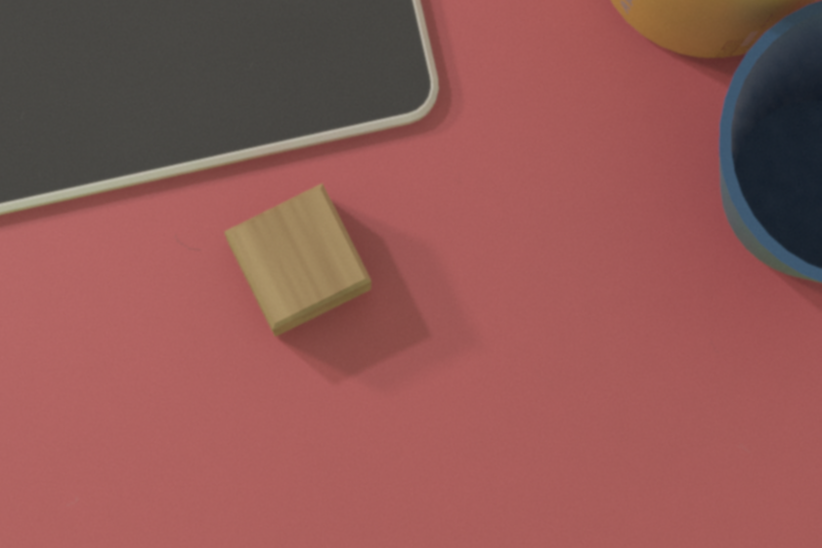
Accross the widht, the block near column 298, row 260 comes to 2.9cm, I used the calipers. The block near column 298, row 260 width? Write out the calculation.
Physical span ≈ 2.9 cm (from the question)
Answer: 2.9 cm
